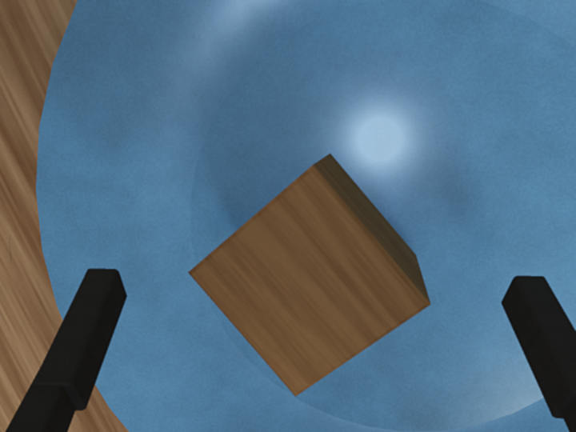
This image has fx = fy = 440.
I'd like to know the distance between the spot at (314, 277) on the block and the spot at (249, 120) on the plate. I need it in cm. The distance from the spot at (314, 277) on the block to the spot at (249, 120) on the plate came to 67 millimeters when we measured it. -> 6.7
